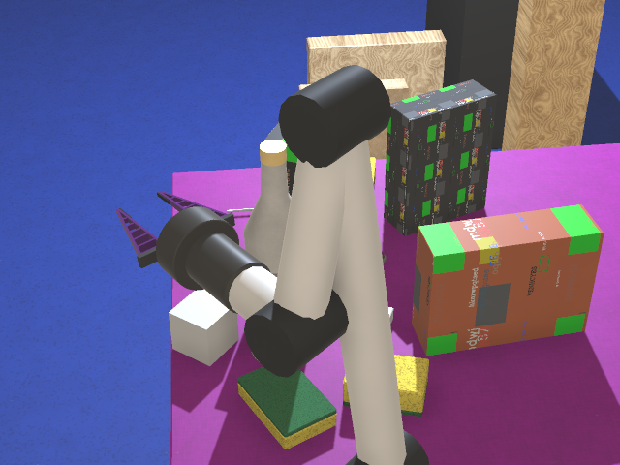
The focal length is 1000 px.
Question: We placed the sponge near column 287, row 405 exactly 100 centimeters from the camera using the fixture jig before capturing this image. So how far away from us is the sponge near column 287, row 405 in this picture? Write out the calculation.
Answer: Depth ≈ 100.0 cm (as stated)
So the depth is 100.0 cm.
